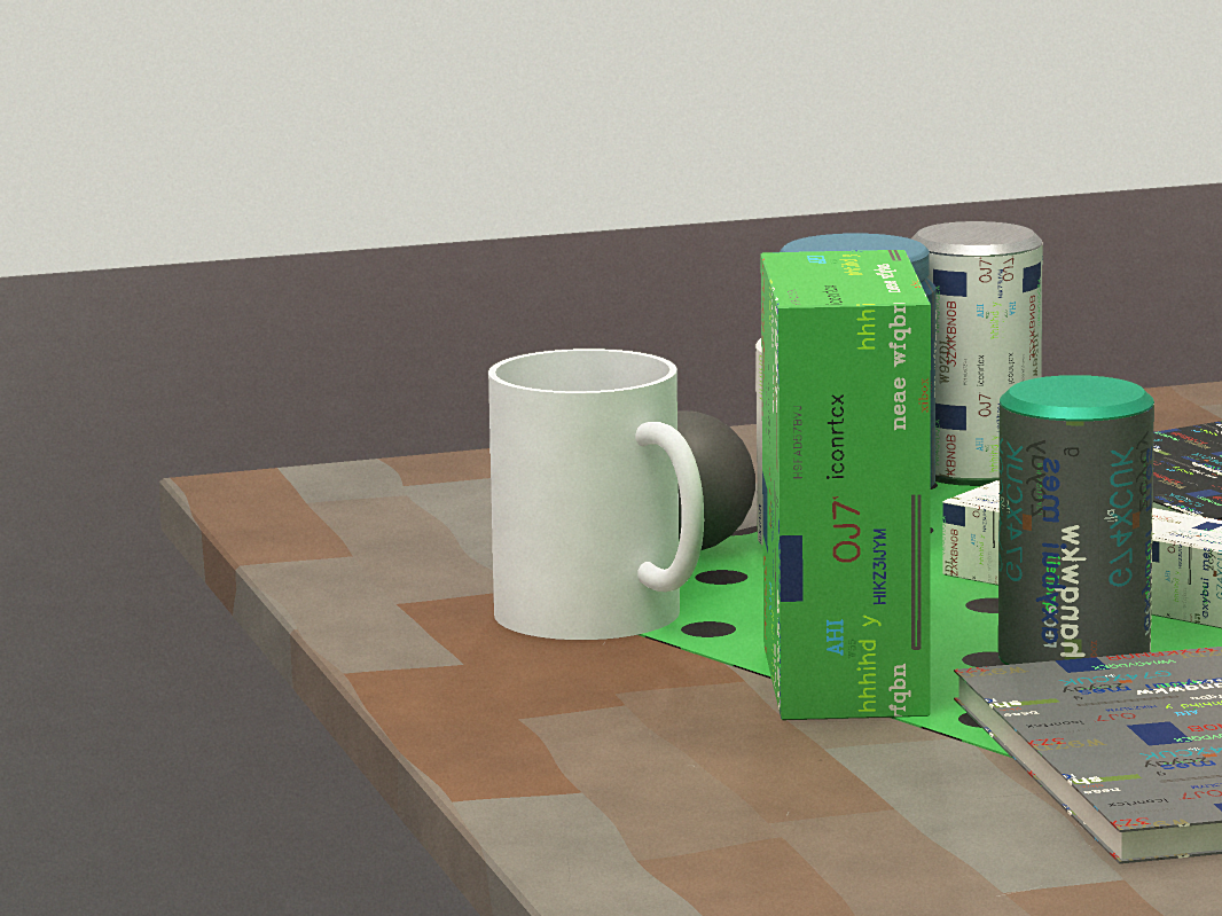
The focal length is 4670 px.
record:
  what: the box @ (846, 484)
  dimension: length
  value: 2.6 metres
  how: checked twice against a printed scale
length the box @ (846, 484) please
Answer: It looks closer to 0.2 metres, so I'd double-check that 2.6 metres.
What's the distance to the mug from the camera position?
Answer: about 2.05 metres
